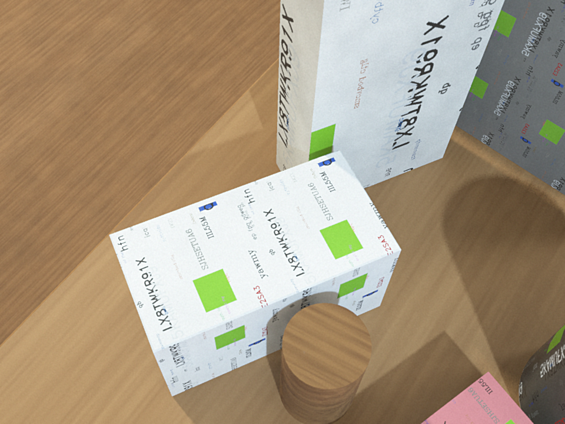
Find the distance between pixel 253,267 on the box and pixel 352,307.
~7.6 cm
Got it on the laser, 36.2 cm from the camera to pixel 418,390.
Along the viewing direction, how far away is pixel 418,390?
36.2 cm
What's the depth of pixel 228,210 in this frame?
~33.3 cm
